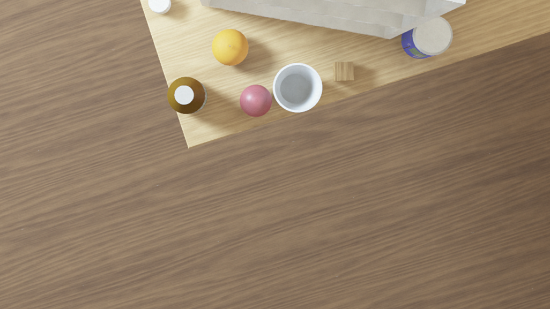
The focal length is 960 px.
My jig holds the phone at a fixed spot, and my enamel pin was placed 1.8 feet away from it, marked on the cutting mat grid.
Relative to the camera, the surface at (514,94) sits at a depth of 8.3 feet.
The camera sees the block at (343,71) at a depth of 5.4 feet.
